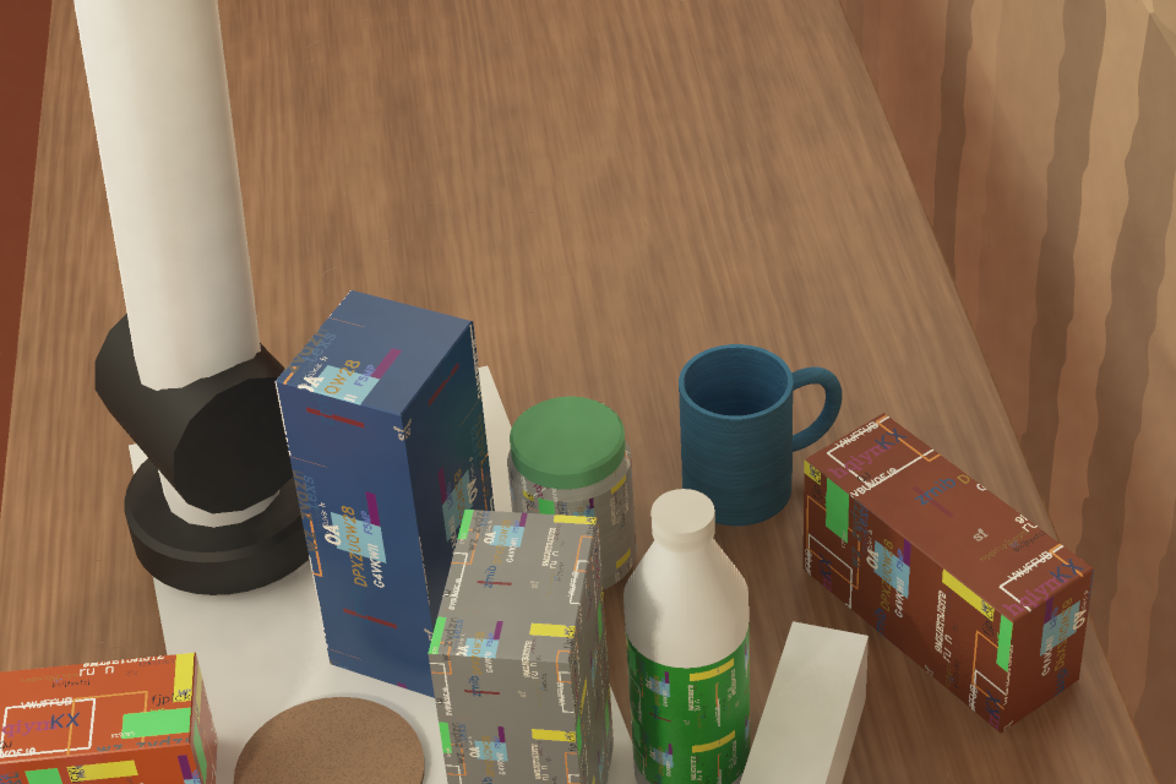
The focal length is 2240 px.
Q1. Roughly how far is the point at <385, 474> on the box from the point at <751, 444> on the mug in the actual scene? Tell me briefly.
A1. Around 248 millimeters.

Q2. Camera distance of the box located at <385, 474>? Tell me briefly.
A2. 1122 millimeters.

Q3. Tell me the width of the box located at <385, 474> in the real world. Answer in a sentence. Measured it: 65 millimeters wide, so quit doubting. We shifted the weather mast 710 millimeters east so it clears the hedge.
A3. I'll go with the given 65 millimeters.

